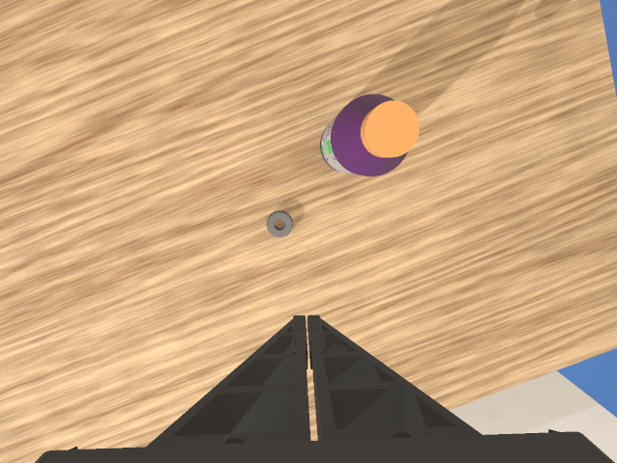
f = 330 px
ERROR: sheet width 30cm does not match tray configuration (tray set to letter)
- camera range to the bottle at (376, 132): 18cm.
